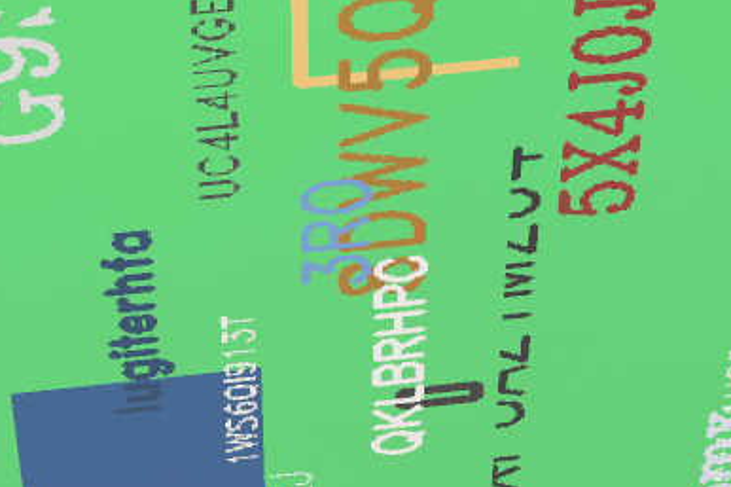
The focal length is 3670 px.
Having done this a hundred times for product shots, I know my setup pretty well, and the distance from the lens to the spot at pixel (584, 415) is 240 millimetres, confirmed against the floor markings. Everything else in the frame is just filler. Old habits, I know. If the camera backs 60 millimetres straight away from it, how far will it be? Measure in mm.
300 millimetres
